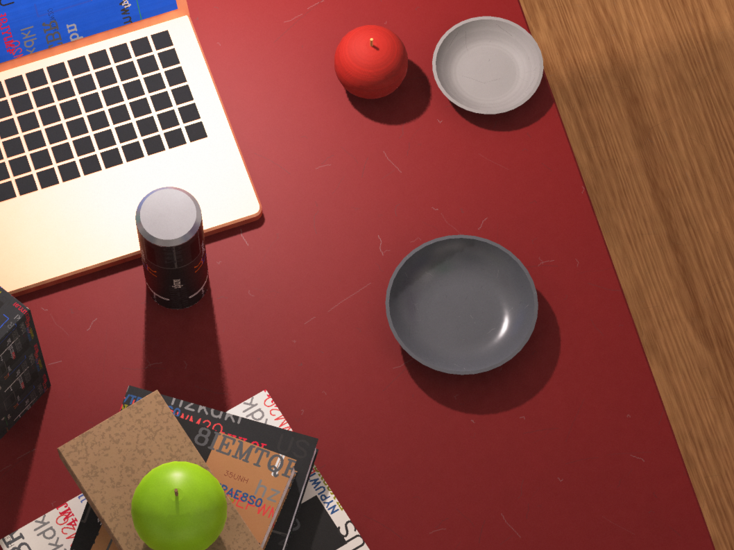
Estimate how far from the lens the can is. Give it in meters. Somewhere near 2.07 meters.
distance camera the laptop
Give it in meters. It's 2.24 meters away.
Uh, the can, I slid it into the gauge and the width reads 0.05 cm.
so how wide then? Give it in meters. 0.05 cm can't be right. It looks like about 0.05 meters.
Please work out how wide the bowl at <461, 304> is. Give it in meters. It measures about 0.13 meters.
